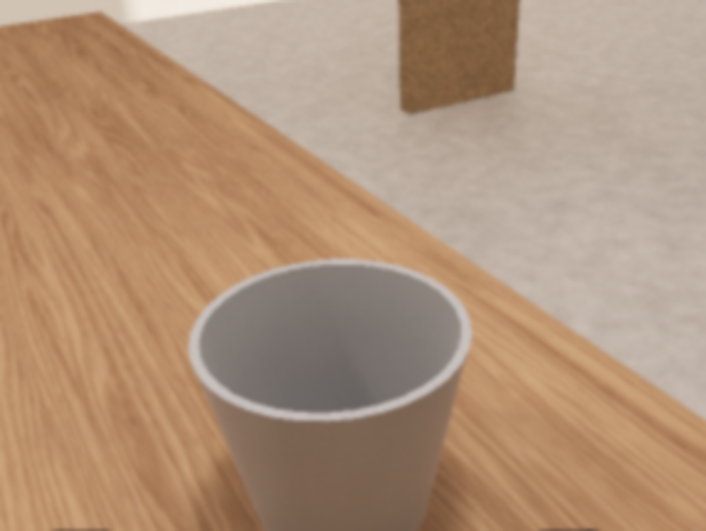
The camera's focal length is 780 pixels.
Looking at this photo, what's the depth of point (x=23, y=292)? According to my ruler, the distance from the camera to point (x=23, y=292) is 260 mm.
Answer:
260 mm
